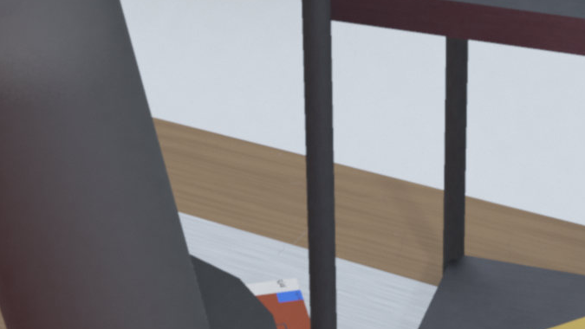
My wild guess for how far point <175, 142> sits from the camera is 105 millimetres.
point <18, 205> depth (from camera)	836 millimetres
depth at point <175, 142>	1442 millimetres
